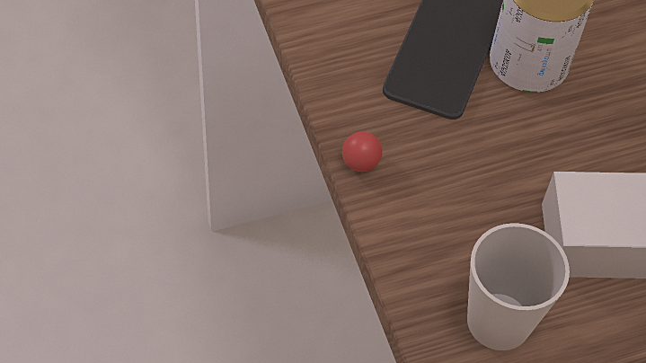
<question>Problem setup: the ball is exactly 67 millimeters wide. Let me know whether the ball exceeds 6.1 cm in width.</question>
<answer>yes</answer>
